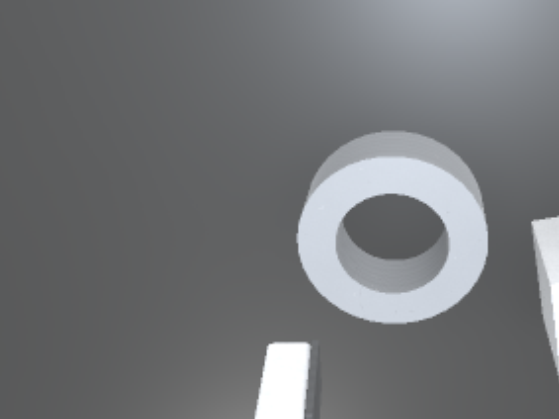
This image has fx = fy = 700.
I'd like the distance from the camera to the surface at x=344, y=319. 230 millimetres
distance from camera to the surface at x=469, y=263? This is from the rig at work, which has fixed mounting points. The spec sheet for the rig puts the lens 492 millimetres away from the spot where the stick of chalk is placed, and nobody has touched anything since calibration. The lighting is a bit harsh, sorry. 192 millimetres
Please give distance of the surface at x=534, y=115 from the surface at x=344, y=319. 90 millimetres
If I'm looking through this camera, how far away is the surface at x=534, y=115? 189 millimetres
